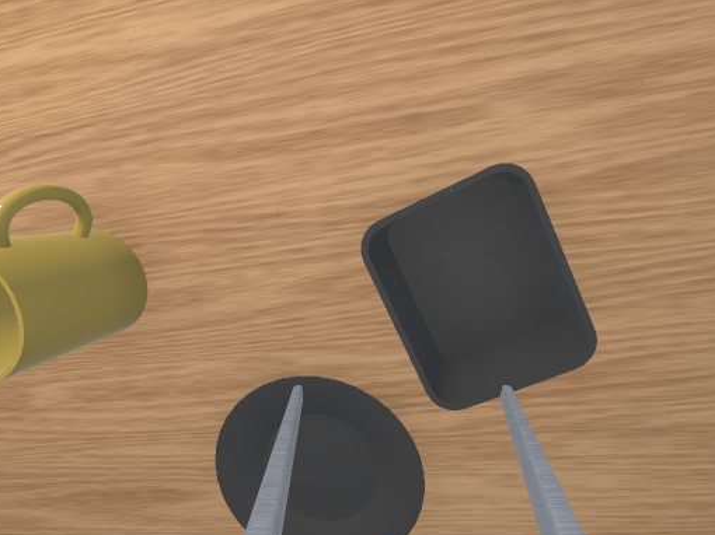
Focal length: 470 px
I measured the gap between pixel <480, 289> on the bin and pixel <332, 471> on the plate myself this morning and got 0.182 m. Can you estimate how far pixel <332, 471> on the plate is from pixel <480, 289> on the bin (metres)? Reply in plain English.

Straight line: 0.182 m.

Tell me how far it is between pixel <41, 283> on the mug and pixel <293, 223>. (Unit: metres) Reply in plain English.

I get 0.153 m.

